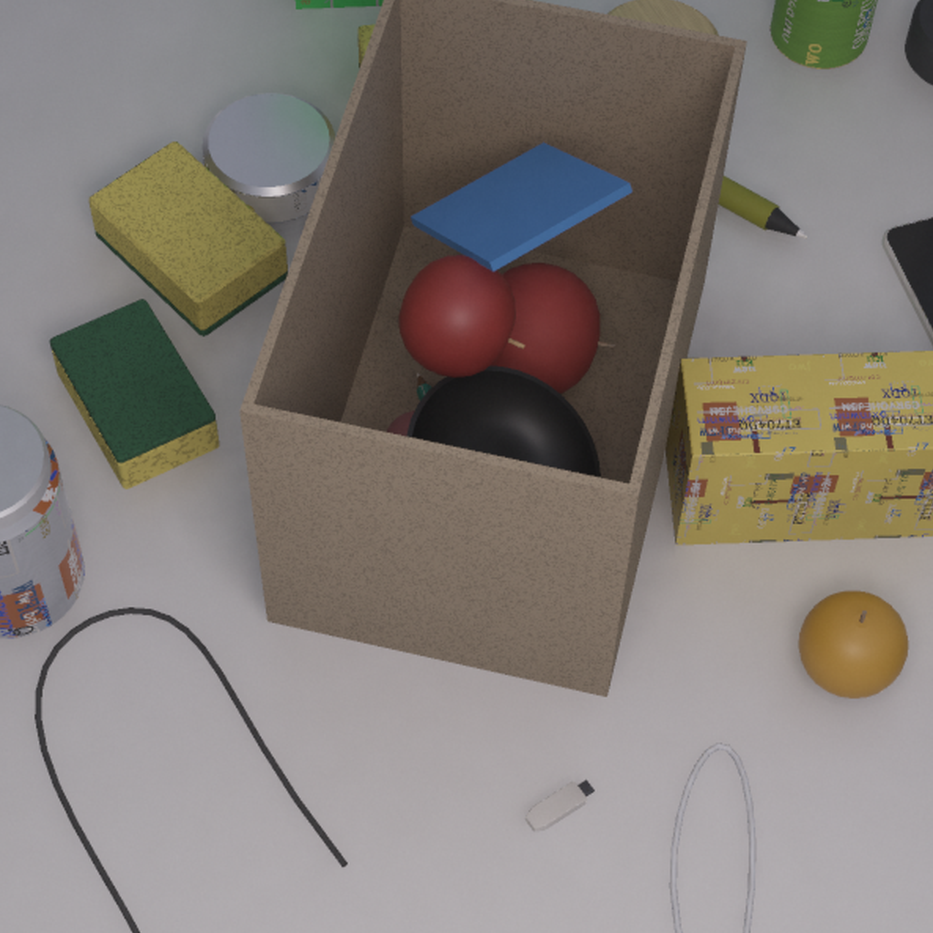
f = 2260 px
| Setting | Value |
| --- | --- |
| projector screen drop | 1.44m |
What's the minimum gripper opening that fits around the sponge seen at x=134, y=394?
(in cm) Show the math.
Distance from the camera ≈ 133.4 cm
Endpoints: (86, 420), (184, 364)
Apparent size = √((184 − 86)² + (420 − 364)²) = 113 px
Actual size = distance from the camera × apparent size ÷ focal length = 133.4 × 113 ÷ 2260 = 6.7 cm
